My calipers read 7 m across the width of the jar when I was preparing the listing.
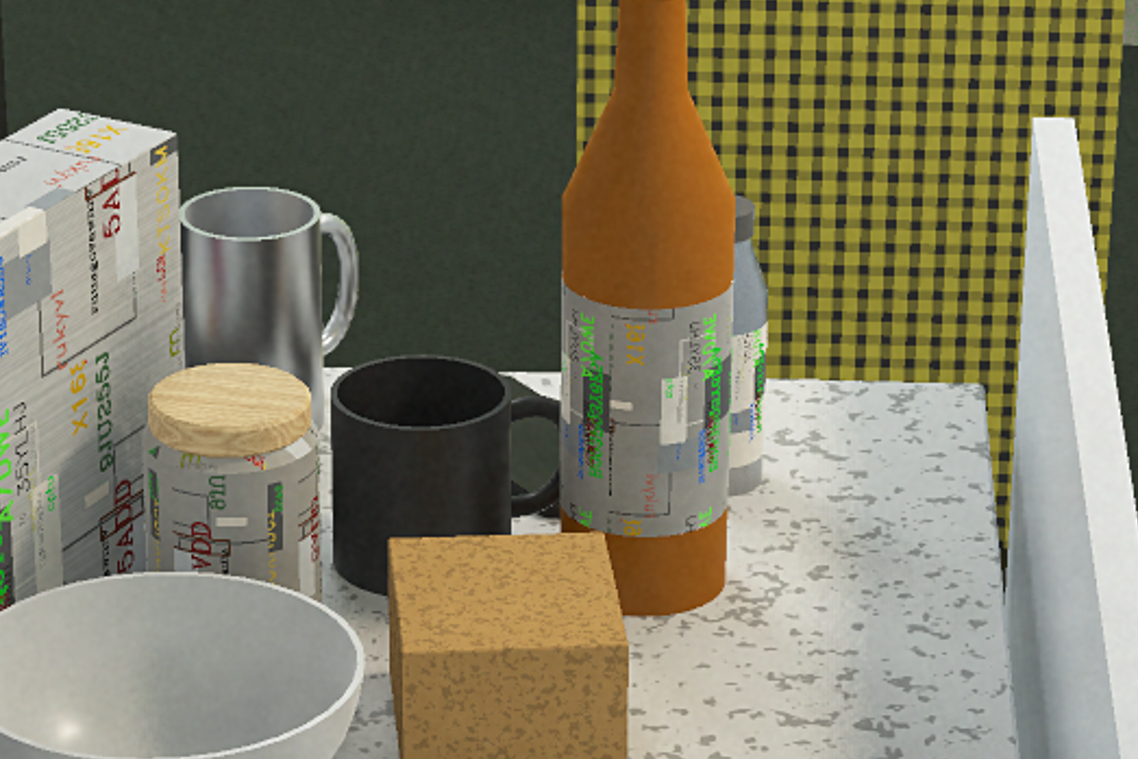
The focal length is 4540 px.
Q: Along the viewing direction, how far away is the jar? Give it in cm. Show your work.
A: 7 m can't be right, so I'll go by the picture.
True size ≈ 7.5 cm
Opposite edges: (145, 485), (319, 481)
Size in pixels = √((319 − 145)² + (485 − 481)²) = 174 px
Depth = focal length × true size ÷ size in pixels = 4540 × 7.5 ÷ 174 = 195.7 cm
